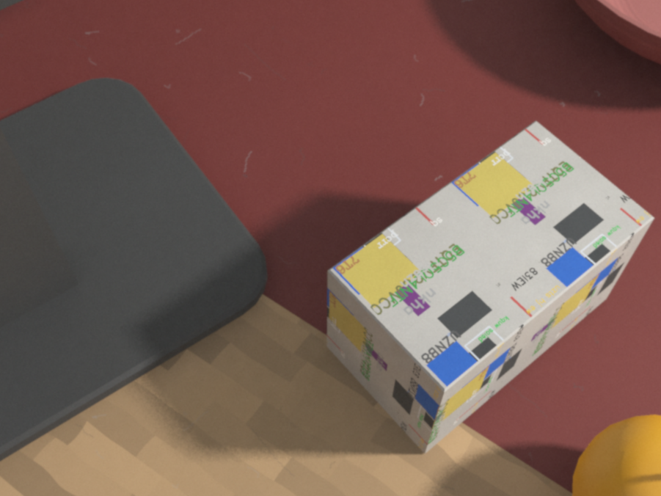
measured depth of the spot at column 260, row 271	41.6 cm
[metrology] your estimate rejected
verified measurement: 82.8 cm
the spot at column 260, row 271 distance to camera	82.8 cm
